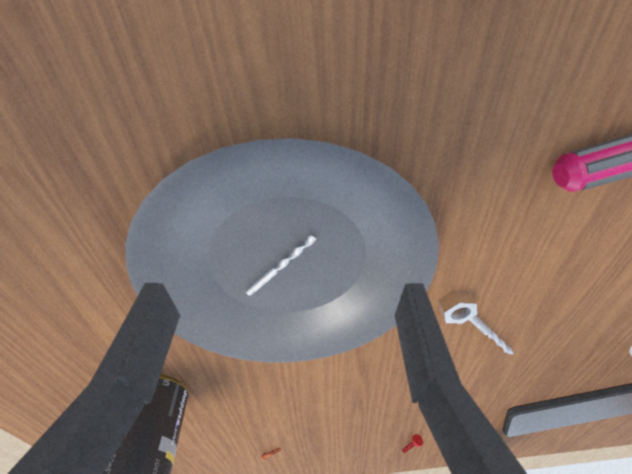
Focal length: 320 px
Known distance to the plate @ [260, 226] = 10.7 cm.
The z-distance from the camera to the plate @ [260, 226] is 10.7 cm.
